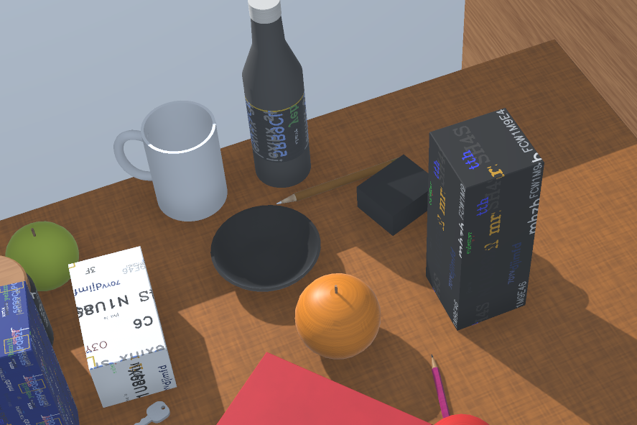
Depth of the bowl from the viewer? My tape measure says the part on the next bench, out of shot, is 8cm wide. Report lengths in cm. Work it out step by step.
True span ~ 10.9 cm
Opposite edges: (211, 248), (320, 248)
Apparent span = 320 - 211 = 109 px
Focal length ~ 1170 px
Depth = focal length * true span / apparent span = 1170 * 10.9 / 109 = 117.0 cm
